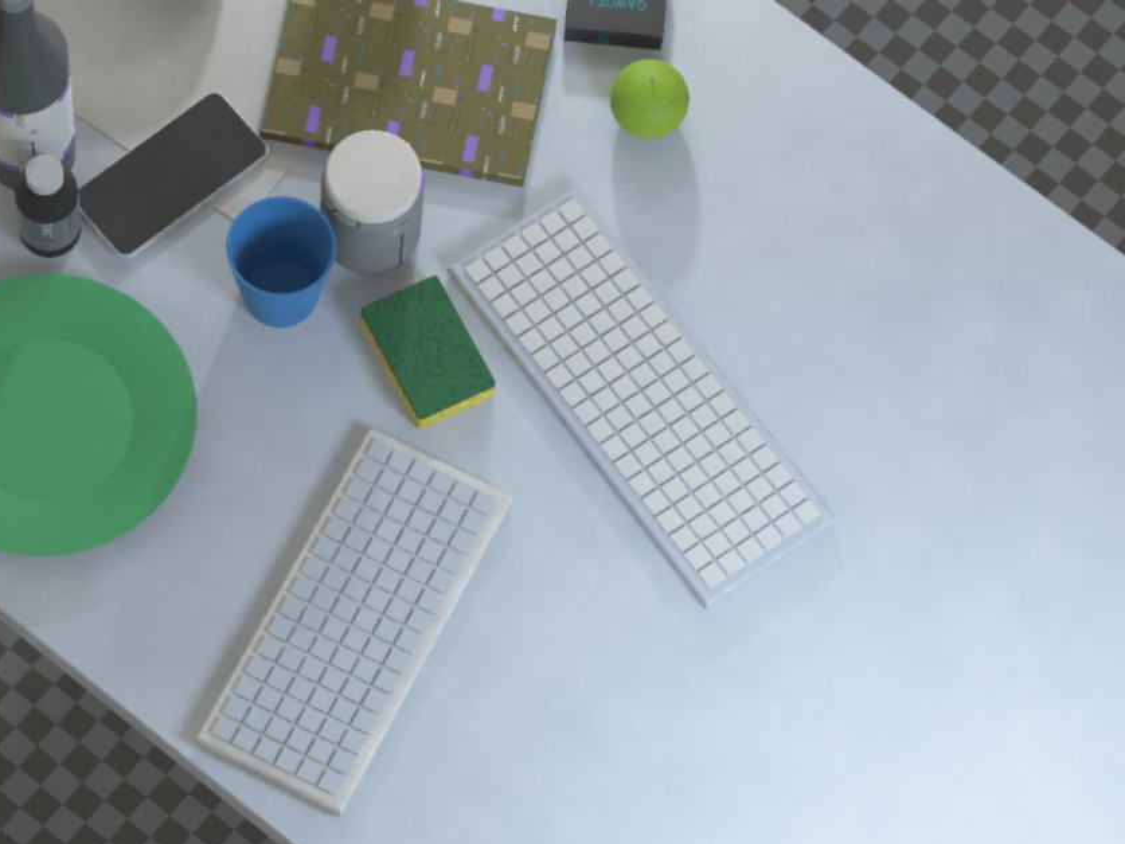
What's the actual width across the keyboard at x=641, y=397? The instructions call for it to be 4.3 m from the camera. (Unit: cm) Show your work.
Depth ≈ 369.0 cm
Edges: (579, 443), (702, 349)
Size in the image = √((702 − 579)² + (443 − 349)²) = 155 px
Focal length ≈ 4530 px
Actual size = depth × size in the image ÷ focal length = 369.0 × 155 ÷ 4530 = 12.6 cm
